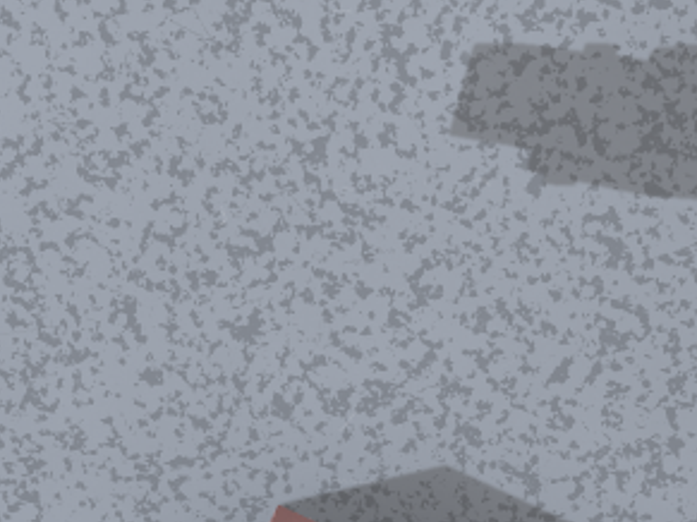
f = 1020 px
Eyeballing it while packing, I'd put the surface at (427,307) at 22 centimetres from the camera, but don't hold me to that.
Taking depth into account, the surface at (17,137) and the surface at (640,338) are 13 centimetres apart.
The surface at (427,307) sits 20 centimetres from the camera.
